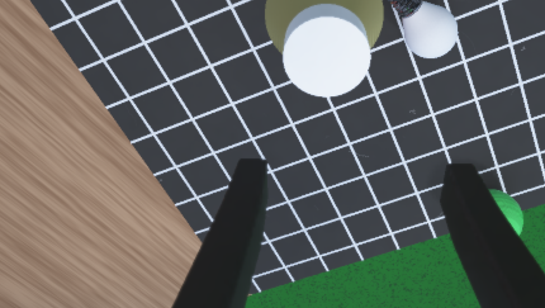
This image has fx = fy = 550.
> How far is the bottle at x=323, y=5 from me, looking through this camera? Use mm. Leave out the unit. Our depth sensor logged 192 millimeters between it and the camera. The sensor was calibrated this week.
192
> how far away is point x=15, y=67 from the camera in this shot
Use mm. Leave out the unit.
354
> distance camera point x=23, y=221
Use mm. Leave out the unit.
427
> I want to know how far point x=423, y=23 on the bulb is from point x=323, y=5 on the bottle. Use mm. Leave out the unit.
121
